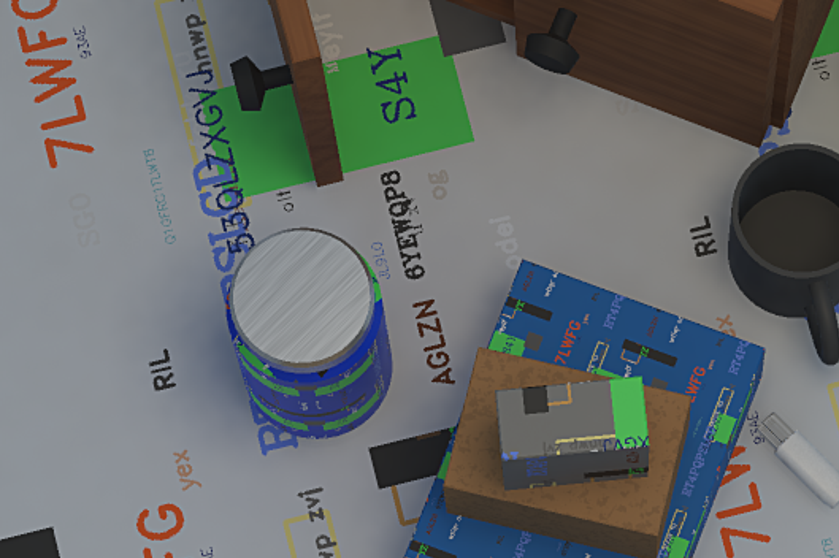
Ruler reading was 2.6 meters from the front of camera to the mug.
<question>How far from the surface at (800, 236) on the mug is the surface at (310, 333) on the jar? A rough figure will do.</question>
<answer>0.3 meters.</answer>
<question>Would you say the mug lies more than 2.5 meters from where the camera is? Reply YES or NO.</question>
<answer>YES.</answer>
